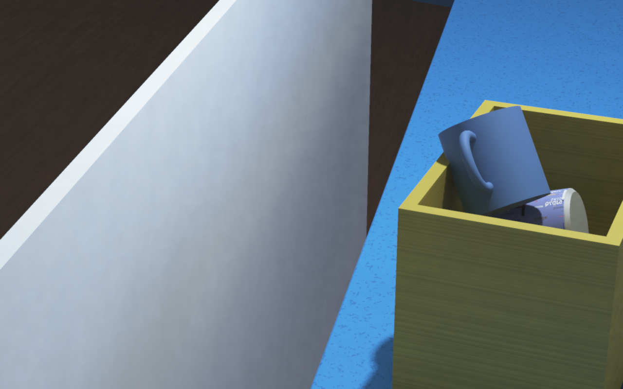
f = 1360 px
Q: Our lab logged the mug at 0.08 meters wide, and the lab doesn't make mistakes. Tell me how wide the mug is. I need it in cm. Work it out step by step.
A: True size = 8.0 cm (your figure)
Answer: 8.0 cm
